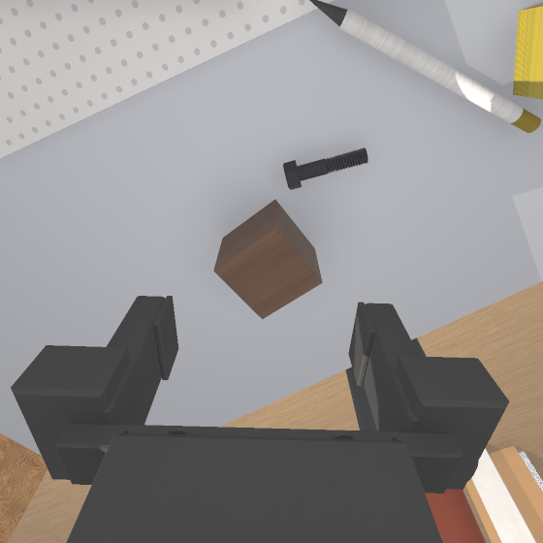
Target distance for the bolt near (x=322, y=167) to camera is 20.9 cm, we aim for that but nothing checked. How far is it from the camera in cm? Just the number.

17.4

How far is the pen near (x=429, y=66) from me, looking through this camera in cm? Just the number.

15.3

